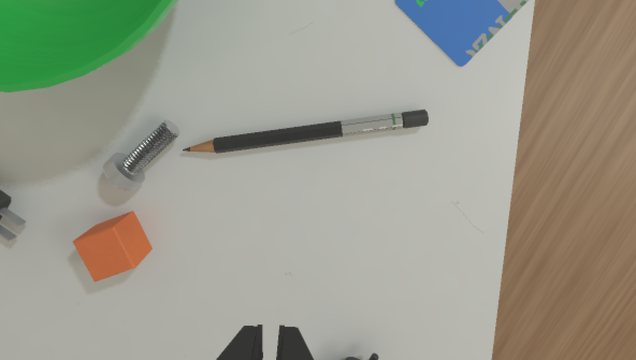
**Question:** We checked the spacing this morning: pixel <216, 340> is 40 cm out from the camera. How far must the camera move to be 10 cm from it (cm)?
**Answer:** That comes to 30 cm.

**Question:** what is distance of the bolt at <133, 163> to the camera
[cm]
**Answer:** It's 33 cm away.

